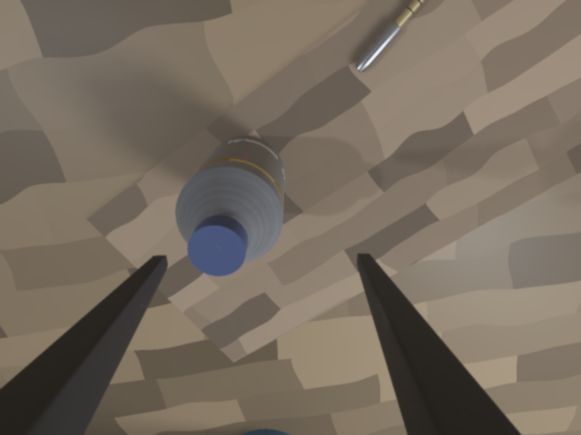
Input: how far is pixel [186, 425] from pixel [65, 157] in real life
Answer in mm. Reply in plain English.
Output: That's roughly 346 mm.
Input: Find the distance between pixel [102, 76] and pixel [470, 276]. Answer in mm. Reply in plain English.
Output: Looks like 375 mm.
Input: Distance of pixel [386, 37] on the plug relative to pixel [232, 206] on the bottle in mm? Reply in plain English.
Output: Around 170 mm, point to point.
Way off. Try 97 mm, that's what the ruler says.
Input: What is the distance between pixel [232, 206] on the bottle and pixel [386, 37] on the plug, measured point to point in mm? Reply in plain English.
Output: No need to estimate: it's 97 mm.
